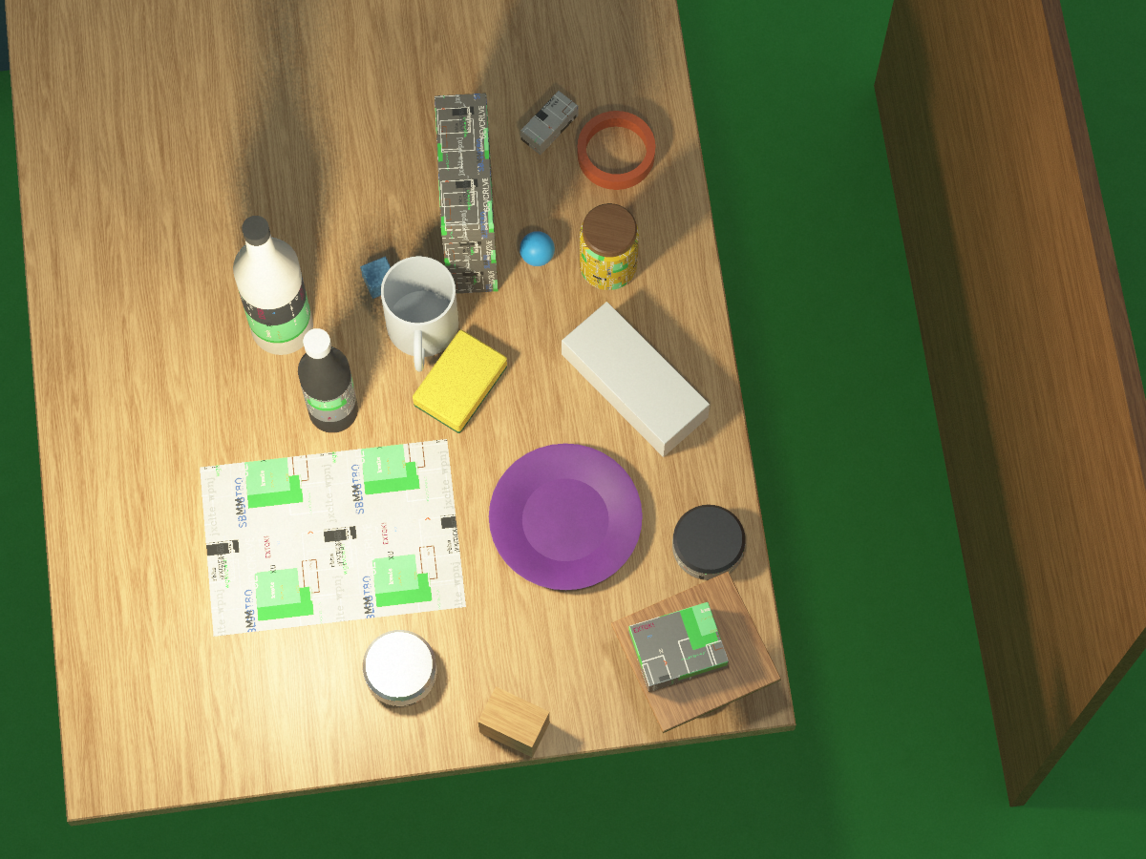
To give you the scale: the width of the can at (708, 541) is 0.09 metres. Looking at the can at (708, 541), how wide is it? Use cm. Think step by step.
Actual size = 9.0 cm (your figure)
No estimate is needed, so the answer is 9.0 cm.
